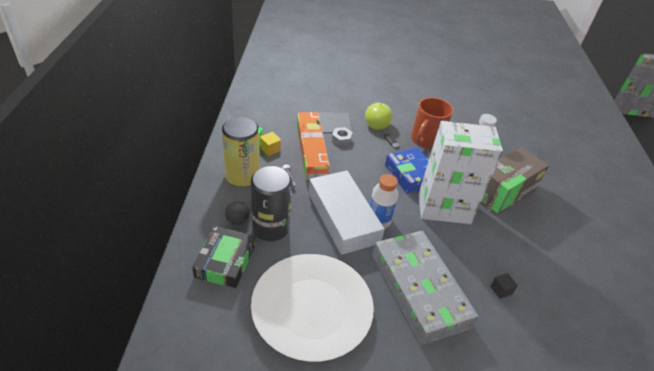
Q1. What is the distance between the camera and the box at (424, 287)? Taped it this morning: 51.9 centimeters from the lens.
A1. 51.9 centimeters

